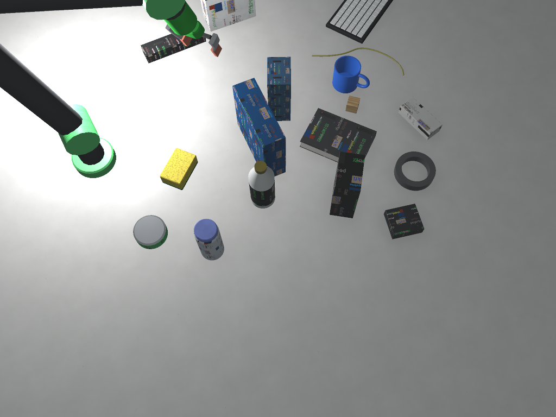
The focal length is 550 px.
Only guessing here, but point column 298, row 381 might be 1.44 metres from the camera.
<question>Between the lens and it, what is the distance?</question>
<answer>approx. 1.31 metres</answer>
